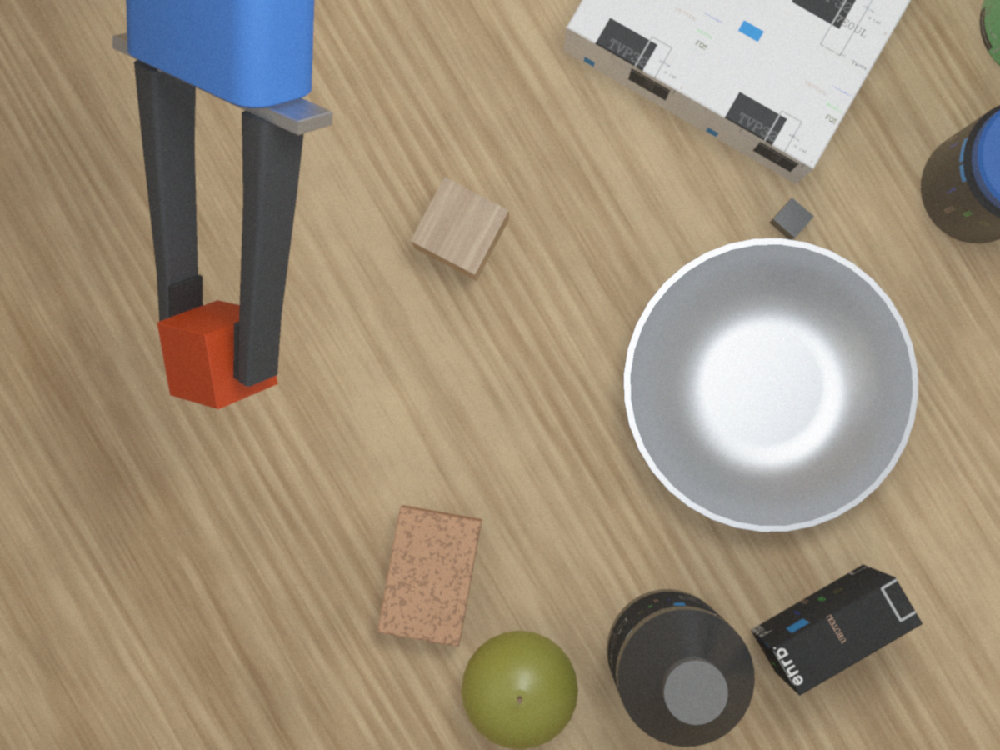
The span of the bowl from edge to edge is 6.3 inches.
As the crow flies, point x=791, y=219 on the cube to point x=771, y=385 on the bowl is 3.7 inches.
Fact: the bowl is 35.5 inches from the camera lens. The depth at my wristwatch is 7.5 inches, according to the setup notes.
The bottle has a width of 2.5 inches.
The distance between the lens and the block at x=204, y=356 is 27 inches.
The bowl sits 35.5 inches from the camera.
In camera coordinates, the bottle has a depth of 29.7 inches.
